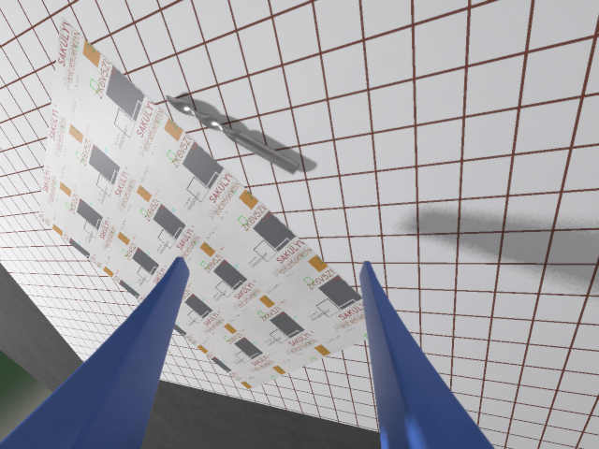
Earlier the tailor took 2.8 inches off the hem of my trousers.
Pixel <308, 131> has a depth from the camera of 6 inches.
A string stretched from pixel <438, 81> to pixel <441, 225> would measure 3 inches.
